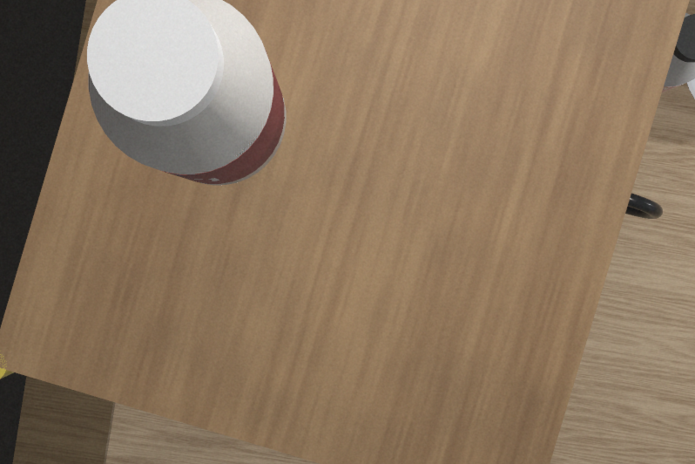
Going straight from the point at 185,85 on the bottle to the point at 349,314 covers 167 millimeters.
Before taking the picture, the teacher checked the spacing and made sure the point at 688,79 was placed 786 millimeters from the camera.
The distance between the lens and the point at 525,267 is 408 millimeters.
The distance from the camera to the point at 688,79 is 786 millimeters.
